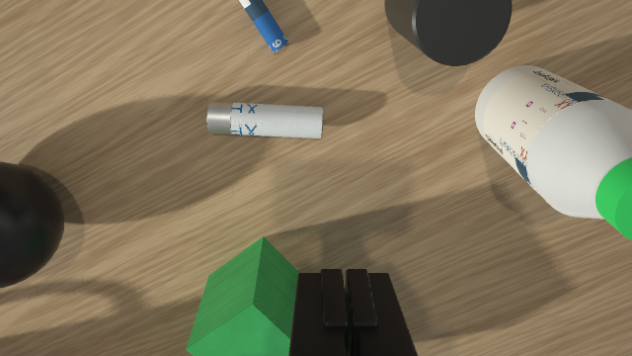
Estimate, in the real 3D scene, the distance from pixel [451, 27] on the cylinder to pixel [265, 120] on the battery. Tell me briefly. That's roughly 11.6 centimeters.
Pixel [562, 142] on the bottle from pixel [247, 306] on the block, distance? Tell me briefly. About 17.4 centimeters, straight-line.
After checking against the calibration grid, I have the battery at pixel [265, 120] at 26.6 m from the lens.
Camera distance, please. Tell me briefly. I think there's been a mix-up: it looks like 26.6 centimeters, not 26.6 m.
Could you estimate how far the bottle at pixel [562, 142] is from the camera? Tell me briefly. That's 19.7 centimeters.
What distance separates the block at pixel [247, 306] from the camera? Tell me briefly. It's roughly 25.9 centimeters from the lens.
